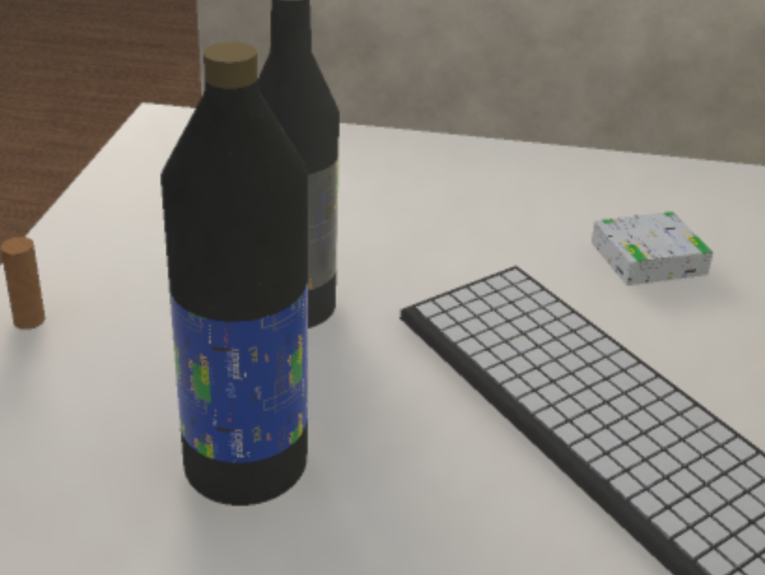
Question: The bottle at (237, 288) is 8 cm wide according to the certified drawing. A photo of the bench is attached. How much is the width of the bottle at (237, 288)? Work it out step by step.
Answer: Real span ≈ 8.0 cm (from the question)
There's nothing to calculate: the width is 8.0 cm.
